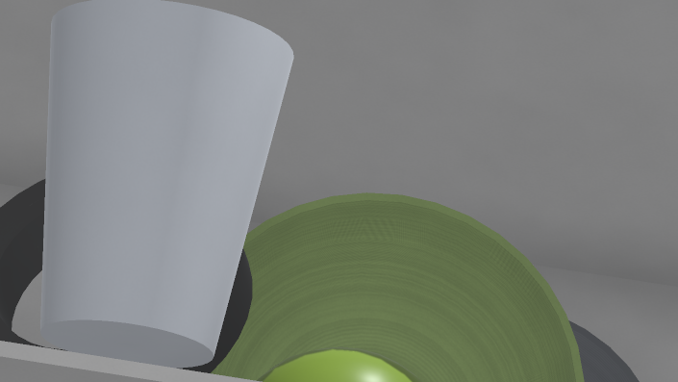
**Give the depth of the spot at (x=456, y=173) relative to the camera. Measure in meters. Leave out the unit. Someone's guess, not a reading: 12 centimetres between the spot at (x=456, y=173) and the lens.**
1.63

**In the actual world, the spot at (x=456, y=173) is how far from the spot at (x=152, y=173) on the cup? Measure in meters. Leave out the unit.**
0.23

